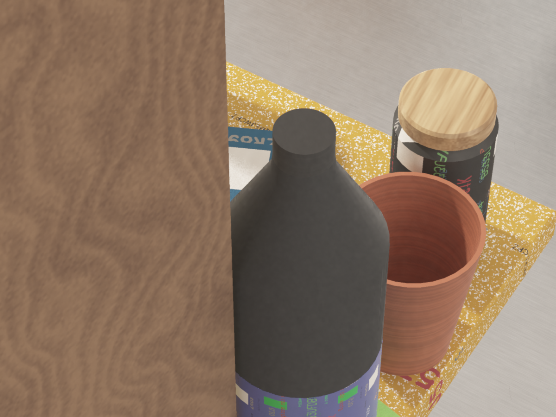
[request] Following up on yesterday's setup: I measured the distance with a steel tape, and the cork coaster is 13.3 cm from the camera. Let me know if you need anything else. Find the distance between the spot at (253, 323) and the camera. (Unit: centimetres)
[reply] 88.7 cm
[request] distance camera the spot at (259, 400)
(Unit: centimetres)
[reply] 93.6 cm
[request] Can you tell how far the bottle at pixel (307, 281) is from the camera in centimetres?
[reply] 86 cm
